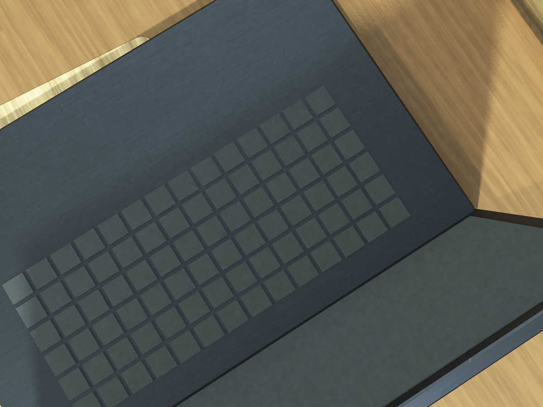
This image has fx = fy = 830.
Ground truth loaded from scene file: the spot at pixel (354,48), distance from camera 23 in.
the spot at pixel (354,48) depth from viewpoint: 23 in
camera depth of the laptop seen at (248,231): 22.2 in
